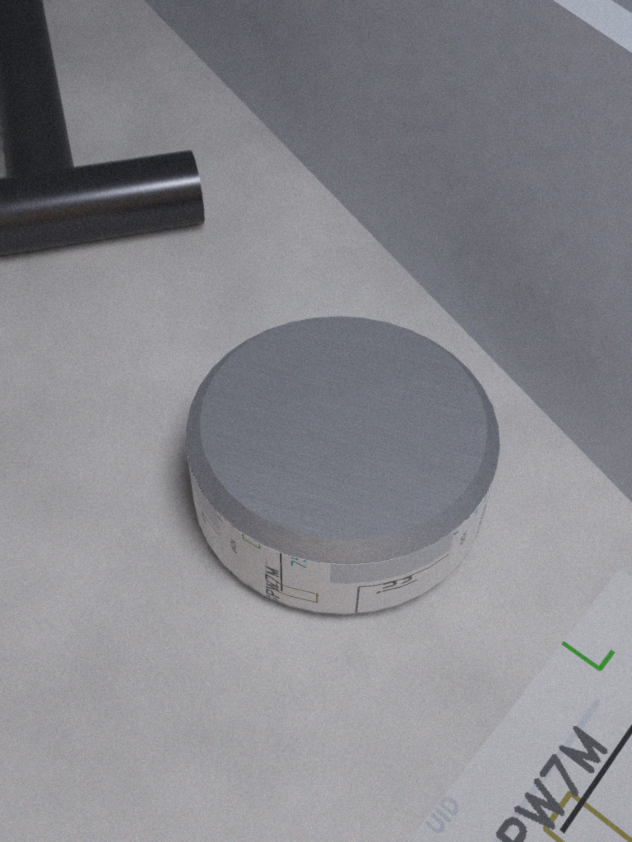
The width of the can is 8.1 cm.
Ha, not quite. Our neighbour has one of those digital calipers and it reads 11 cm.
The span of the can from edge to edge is 11 cm.
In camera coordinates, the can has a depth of 33.5 cm.
